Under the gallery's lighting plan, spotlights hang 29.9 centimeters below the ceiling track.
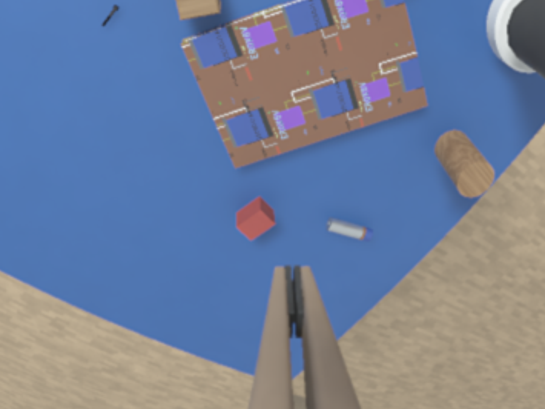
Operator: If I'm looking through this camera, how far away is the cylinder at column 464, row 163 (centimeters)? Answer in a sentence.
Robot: The camera is separated from the cylinder at column 464, row 163 by 41.9 centimeters.
